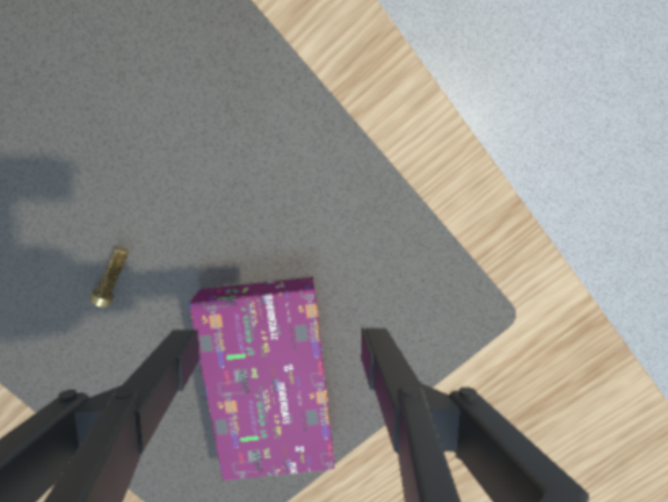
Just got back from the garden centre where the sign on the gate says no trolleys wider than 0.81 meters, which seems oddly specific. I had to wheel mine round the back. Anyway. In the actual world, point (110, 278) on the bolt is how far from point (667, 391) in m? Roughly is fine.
1.7 meters.
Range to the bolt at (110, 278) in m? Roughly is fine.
0.29 meters.
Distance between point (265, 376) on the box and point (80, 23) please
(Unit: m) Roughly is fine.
0.26 meters.
